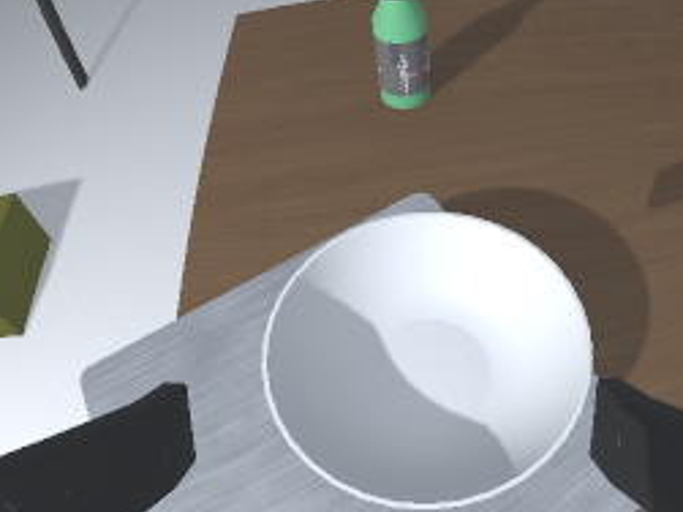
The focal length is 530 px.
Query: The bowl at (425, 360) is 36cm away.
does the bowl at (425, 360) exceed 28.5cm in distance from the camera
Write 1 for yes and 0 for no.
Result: 1
